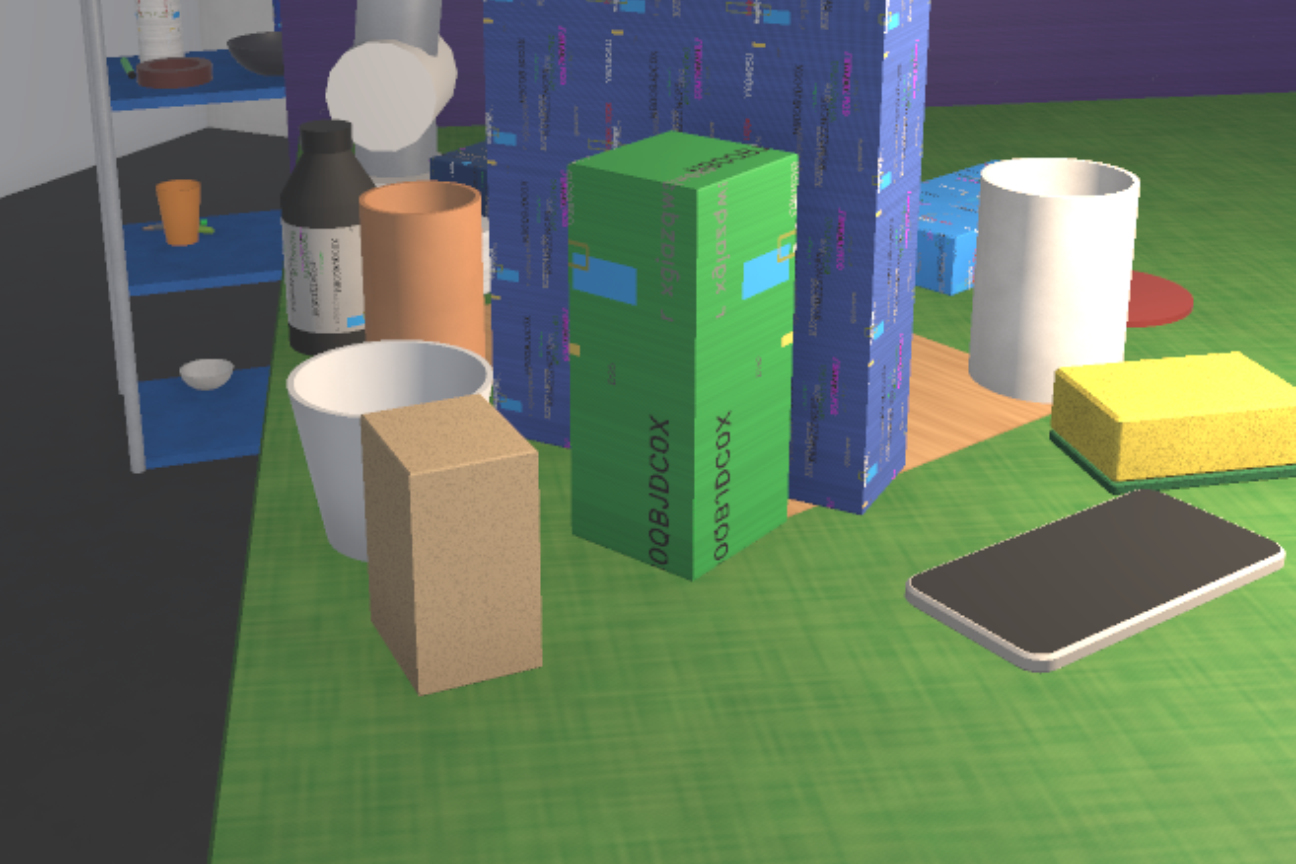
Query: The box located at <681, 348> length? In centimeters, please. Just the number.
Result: 19
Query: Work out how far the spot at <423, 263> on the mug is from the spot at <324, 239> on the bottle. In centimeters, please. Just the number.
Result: 9.3
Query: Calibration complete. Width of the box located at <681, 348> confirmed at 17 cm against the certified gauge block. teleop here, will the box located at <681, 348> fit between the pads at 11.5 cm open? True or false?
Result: False
